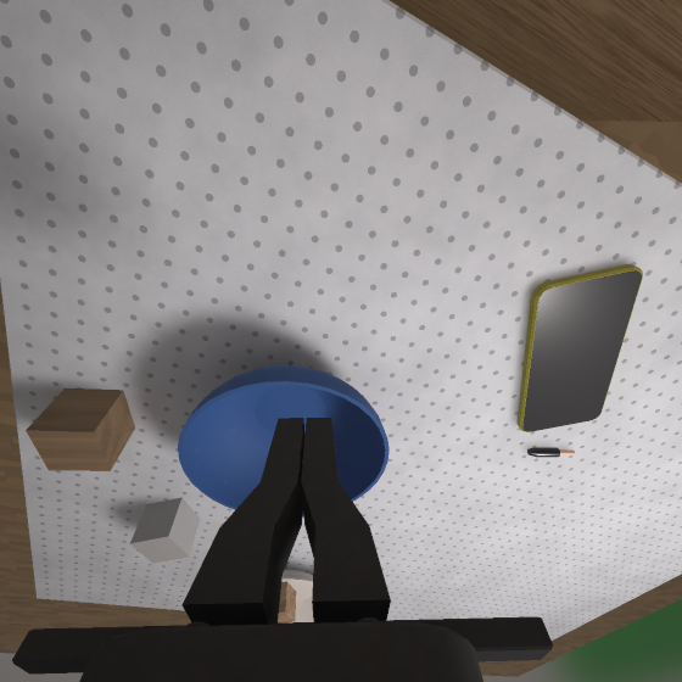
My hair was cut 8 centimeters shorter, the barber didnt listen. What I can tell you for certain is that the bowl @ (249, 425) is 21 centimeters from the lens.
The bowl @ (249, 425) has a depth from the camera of 21 centimeters.
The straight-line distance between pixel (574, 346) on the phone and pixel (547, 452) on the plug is 9 centimeters.
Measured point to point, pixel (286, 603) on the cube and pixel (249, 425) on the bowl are 22 centimeters apart.
